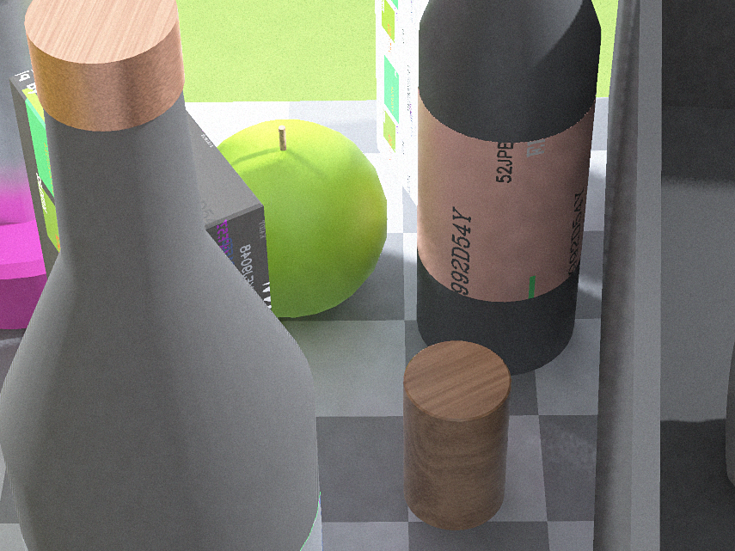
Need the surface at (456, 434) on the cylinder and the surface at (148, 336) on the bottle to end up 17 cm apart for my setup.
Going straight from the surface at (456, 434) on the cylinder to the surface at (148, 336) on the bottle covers 22.6 cm.
